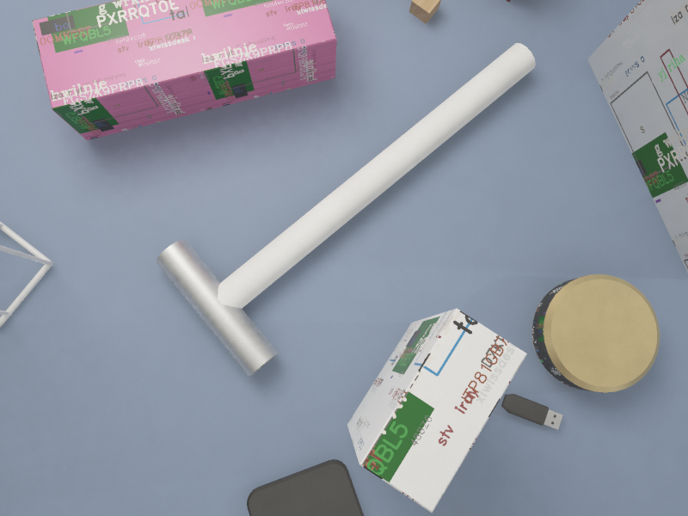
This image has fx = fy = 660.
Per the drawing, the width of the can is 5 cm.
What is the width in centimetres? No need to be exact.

5 cm

